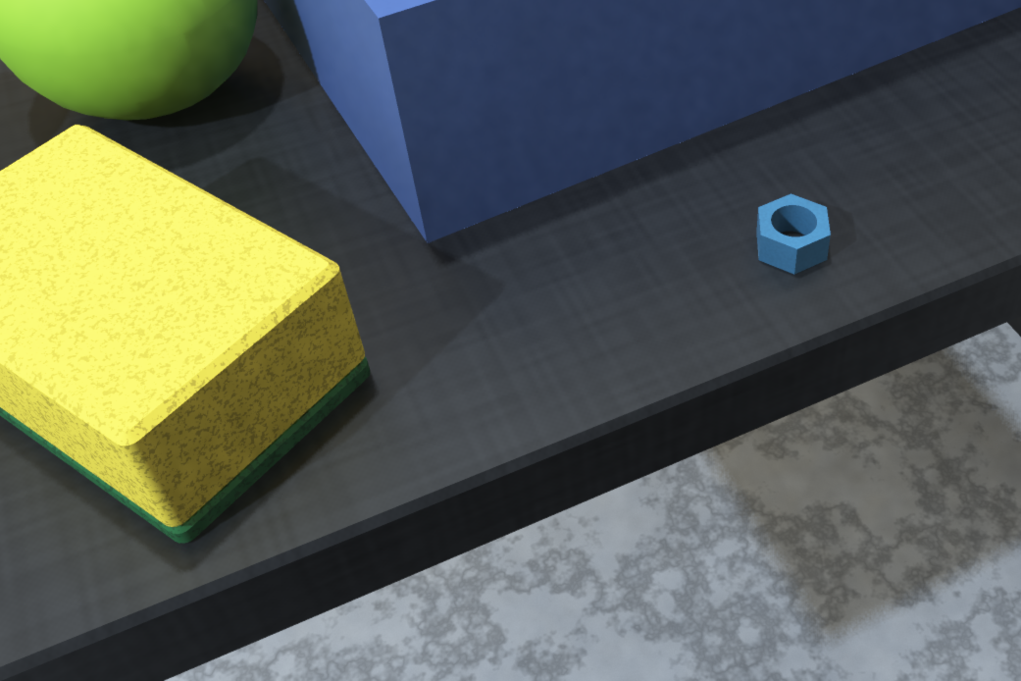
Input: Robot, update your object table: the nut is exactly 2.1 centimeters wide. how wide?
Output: 2.1 centimeters
